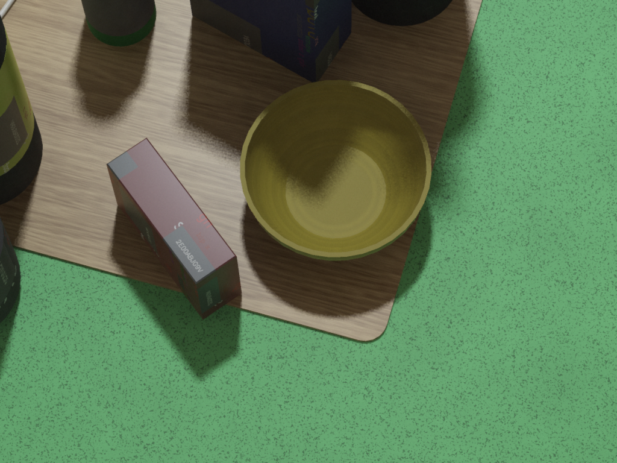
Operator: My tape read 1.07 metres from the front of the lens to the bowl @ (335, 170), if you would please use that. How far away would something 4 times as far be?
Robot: That would be 4.28 metres.
